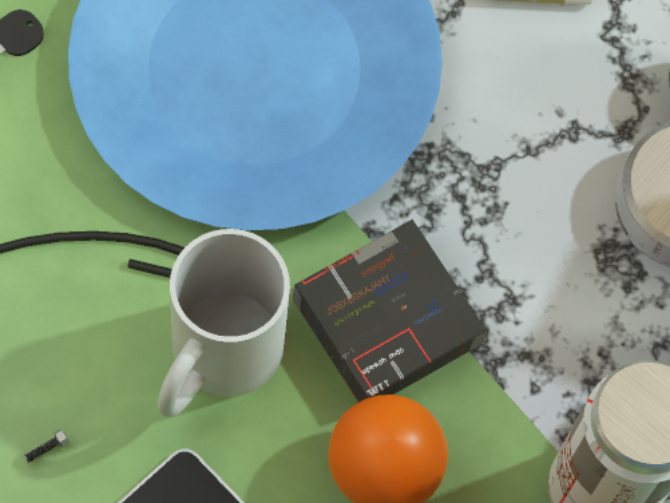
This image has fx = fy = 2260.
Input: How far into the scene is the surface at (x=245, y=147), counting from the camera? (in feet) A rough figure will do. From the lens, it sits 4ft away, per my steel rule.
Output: That's given as 4ft.
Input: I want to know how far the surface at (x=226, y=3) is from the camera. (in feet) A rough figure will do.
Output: It's 4ft away.
